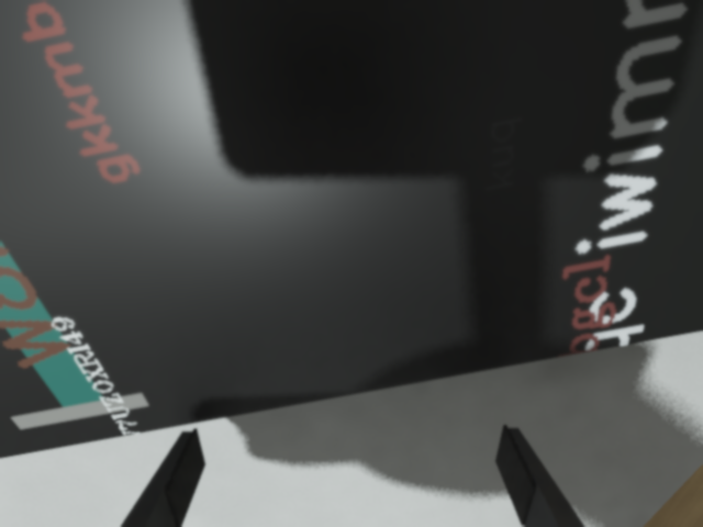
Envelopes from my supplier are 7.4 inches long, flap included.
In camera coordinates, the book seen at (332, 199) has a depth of 2.5 inches.
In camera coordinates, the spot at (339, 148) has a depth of 2.4 inches.
